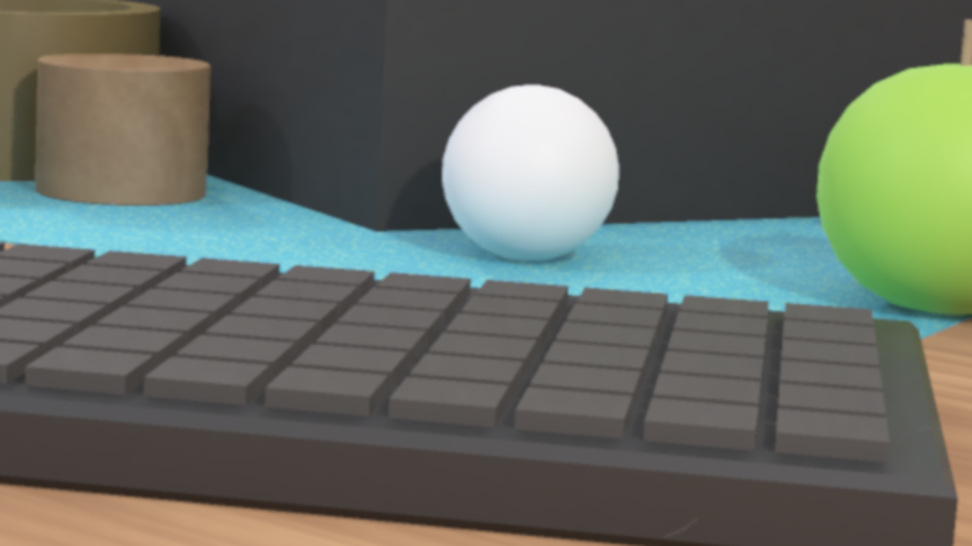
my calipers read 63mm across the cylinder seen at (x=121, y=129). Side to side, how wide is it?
It's 63mm, as stated.
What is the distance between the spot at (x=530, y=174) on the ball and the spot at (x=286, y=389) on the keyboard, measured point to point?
It comes to 290mm.
